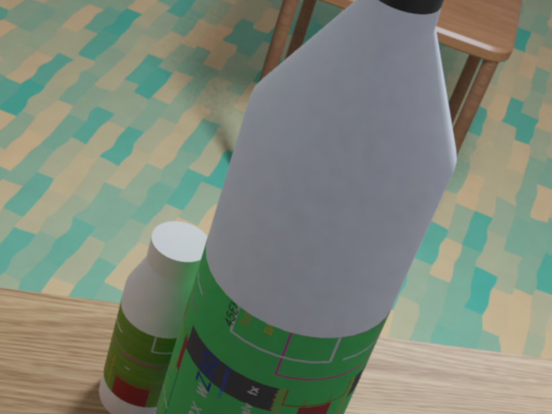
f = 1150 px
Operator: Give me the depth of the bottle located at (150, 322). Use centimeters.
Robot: About 57.4cm.
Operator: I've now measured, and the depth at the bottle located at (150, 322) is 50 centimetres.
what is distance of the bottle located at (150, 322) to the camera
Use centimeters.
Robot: According to the information above, 50cm.
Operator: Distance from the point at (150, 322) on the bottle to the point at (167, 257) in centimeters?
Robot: I get 3.4cm.
